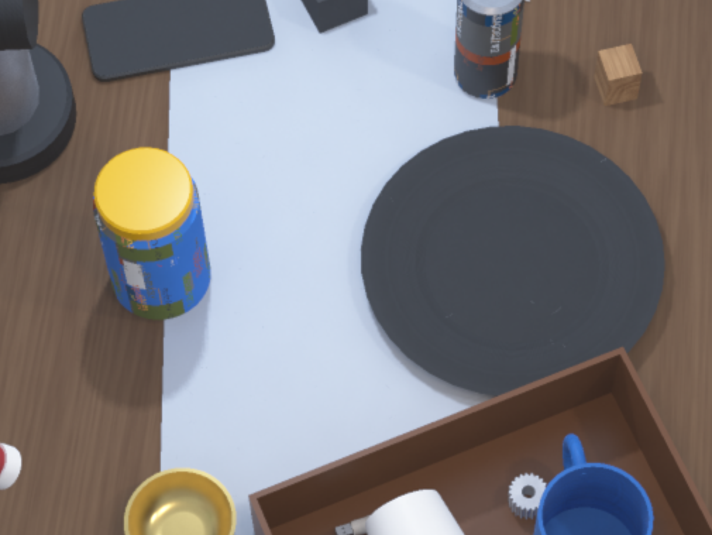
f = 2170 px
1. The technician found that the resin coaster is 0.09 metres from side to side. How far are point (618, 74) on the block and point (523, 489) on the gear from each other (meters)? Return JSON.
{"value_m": 0.36}
